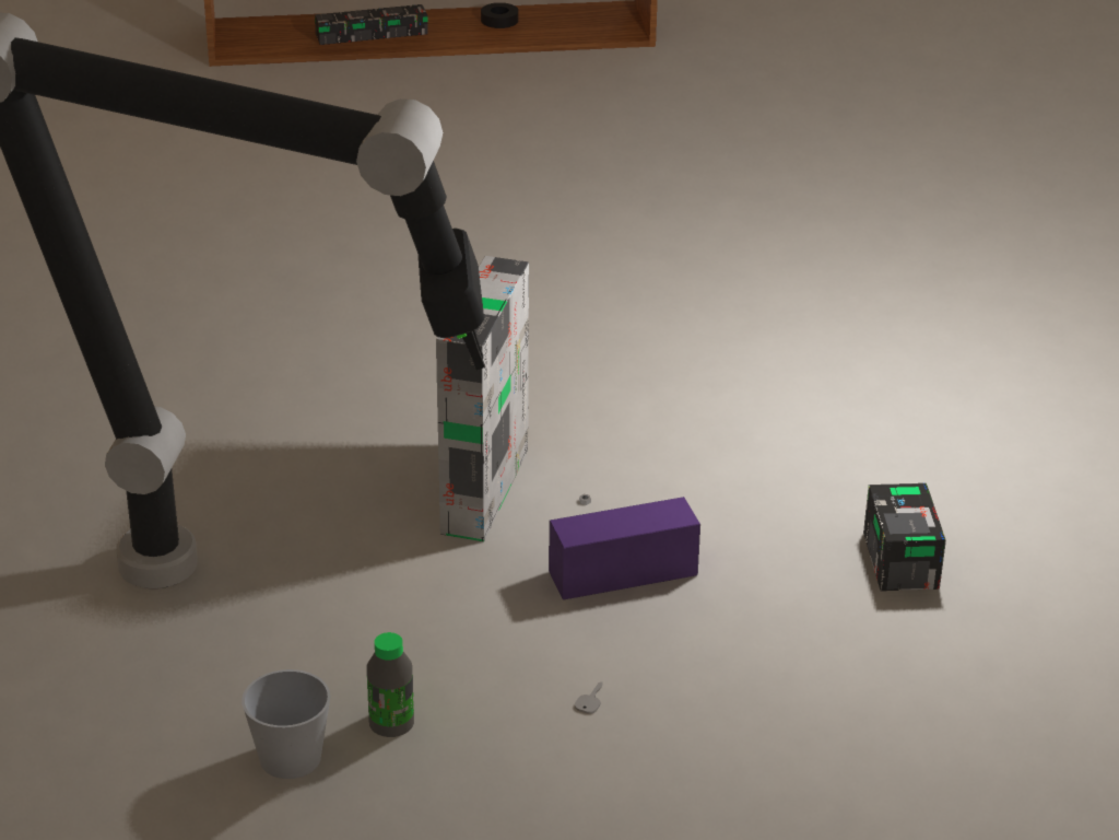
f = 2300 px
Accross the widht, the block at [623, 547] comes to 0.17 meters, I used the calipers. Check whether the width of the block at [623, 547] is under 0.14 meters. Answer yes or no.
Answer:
no
